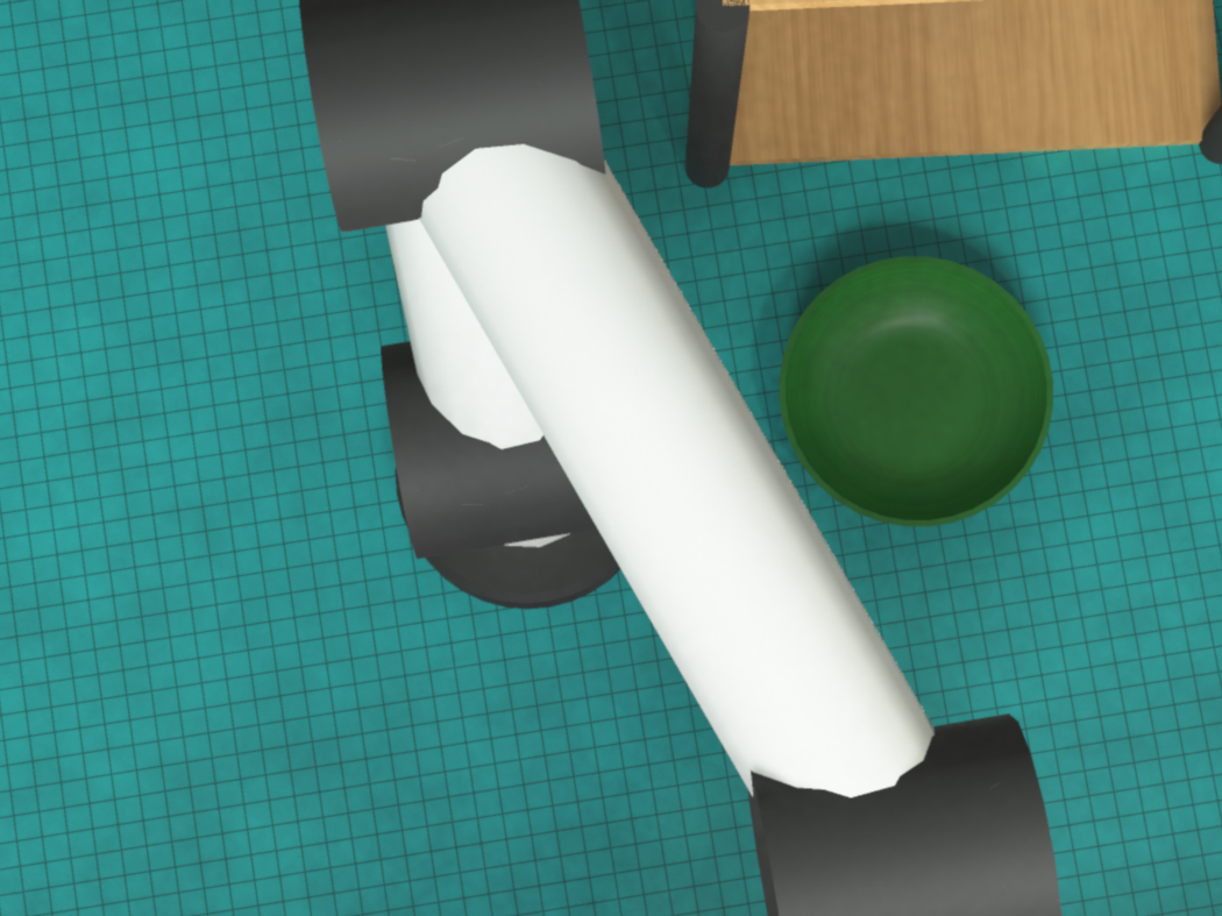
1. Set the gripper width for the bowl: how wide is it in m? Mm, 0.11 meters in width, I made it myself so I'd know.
0.11 meters
